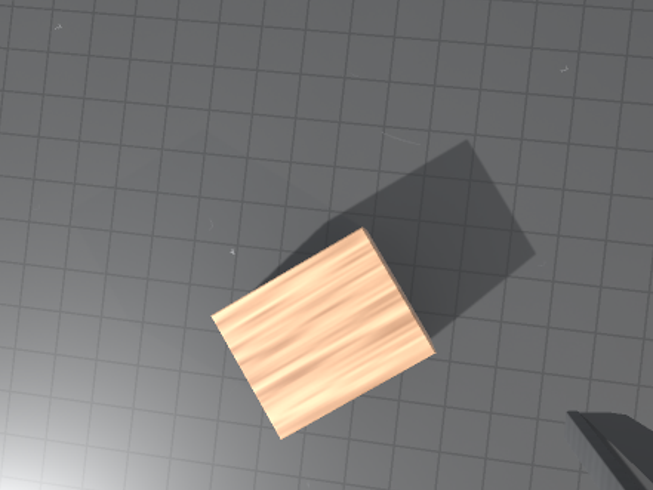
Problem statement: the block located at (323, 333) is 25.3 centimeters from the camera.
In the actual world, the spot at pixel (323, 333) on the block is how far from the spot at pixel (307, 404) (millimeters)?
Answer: 25 millimetres
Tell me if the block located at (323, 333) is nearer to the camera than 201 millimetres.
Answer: nope
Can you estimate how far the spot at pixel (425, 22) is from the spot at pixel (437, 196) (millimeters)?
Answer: 68 millimetres
